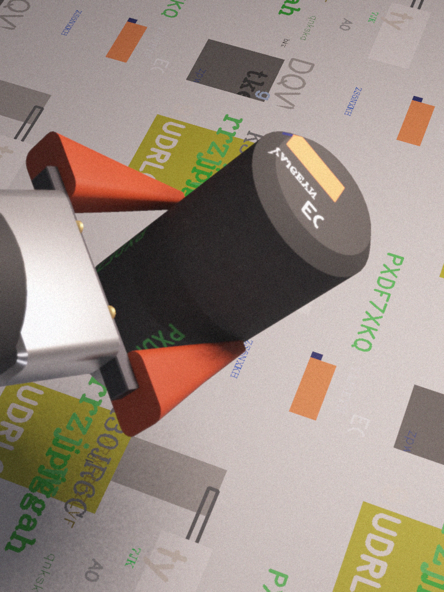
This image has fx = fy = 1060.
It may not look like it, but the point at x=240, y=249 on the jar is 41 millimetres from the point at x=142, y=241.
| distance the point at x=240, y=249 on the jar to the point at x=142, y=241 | 41 millimetres |
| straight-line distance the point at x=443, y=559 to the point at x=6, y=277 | 230 millimetres |
